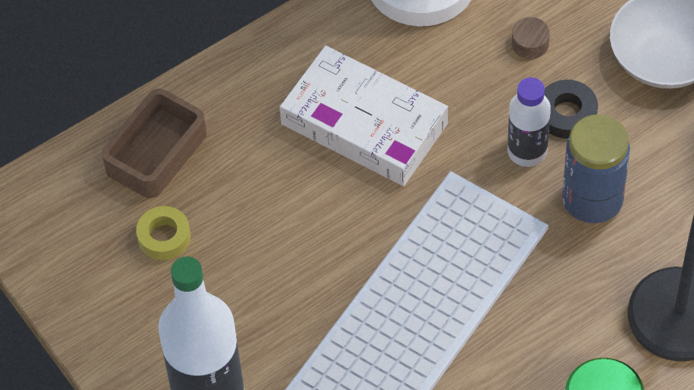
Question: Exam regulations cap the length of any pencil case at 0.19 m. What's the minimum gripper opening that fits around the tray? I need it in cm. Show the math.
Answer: Distance ~ 276.5 cm
Edges: (126, 120), (182, 165)
Apparent size = sqrt((182 - 126)**2 + (165 - 120)**2) = 72 px
Focal length ~ 2450 px
Actual size = distance * apparent size / focal length = 276.5 * 72 / 2450 = 8.1 cm
